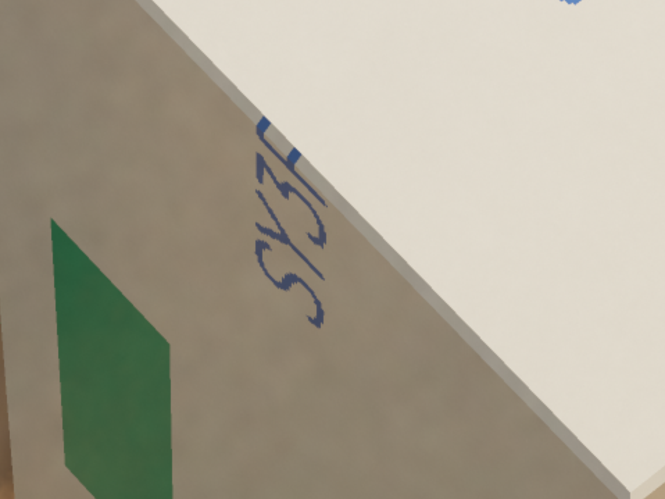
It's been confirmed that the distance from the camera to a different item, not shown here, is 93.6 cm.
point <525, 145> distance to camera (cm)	43.9
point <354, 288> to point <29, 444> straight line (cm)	11.2
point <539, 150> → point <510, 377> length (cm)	2
